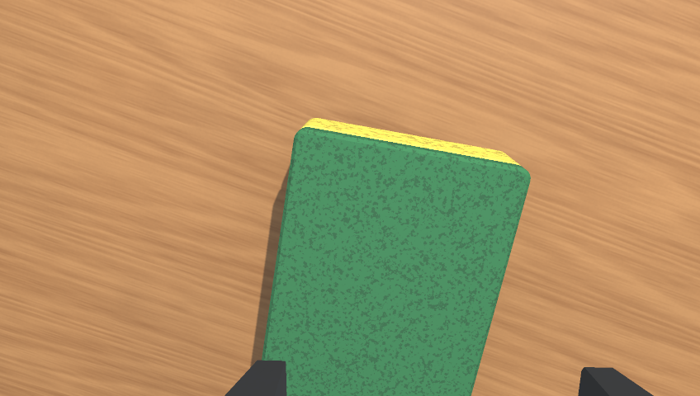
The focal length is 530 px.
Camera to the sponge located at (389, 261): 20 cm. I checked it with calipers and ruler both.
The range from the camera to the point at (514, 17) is 21 cm.
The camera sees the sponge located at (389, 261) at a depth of 20 cm.
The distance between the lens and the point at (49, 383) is 27 cm.
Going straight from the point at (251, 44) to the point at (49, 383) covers 20 cm.
